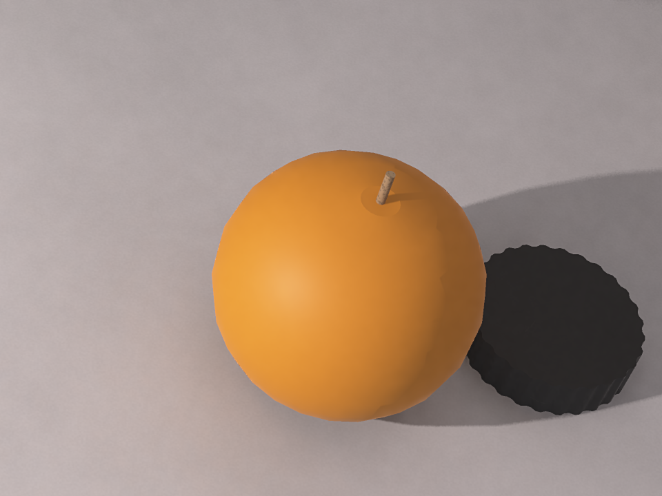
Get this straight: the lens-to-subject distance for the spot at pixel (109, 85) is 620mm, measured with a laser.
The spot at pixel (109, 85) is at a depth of 620mm.
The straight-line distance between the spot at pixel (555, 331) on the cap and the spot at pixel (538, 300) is 13mm.
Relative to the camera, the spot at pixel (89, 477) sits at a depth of 513mm.
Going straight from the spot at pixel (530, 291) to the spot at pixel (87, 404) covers 150mm.
